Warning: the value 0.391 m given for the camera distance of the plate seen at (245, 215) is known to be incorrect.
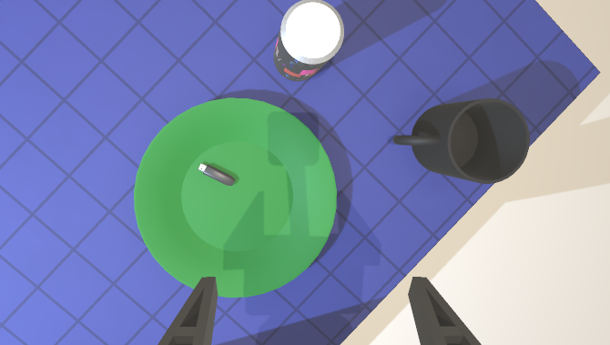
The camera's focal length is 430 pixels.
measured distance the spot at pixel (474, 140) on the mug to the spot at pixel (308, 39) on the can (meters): 0.265
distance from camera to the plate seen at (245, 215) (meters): 0.485
